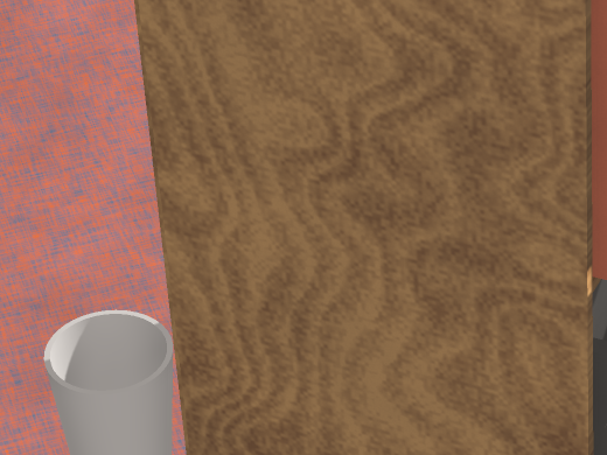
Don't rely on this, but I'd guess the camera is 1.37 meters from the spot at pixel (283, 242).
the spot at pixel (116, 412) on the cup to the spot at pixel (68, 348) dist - 0.06 meters
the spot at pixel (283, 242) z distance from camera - 1.22 meters
